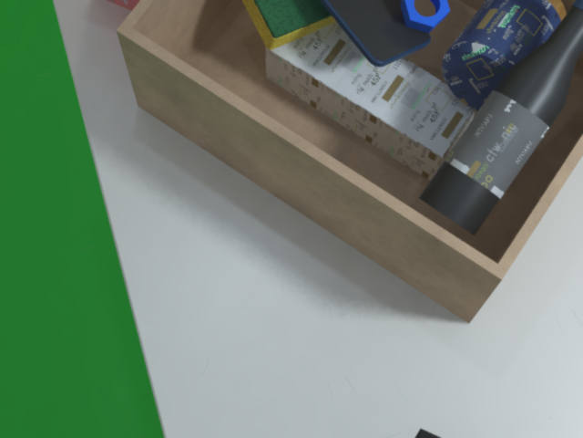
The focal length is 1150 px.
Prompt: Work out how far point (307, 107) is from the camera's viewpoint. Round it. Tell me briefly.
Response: The camera is separated from point (307, 107) by 118 cm.

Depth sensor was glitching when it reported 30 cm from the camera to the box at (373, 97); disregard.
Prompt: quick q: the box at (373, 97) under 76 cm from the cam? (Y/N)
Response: N

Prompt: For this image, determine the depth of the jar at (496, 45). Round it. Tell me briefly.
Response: The jar at (496, 45) is at a depth of 104 cm.

